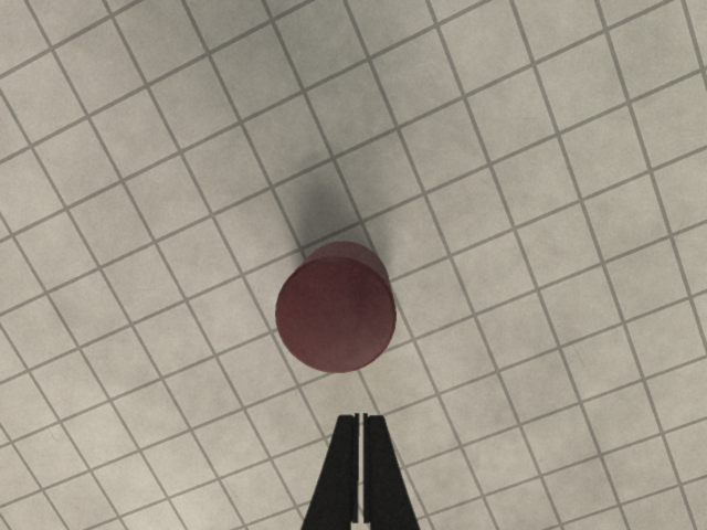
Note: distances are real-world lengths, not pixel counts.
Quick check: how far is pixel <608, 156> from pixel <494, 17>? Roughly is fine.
0.08 metres.
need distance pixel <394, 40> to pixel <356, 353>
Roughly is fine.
0.13 metres.
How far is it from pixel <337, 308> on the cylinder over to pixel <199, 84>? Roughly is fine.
0.12 metres.
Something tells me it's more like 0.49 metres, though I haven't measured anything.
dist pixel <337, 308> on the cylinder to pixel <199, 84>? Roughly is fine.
0.12 metres.
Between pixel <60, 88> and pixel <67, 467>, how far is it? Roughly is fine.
0.19 metres.
